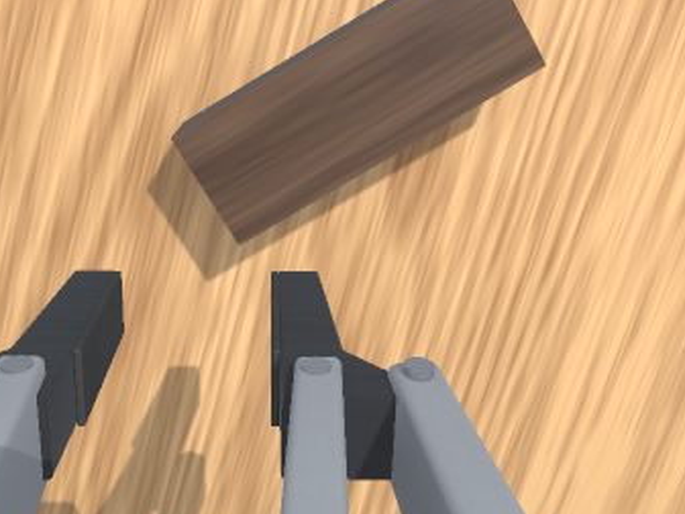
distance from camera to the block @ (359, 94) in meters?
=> 0.199 m
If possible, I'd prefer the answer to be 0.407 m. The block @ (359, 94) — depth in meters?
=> 0.199 m
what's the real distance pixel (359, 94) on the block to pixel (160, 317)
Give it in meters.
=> 0.108 m
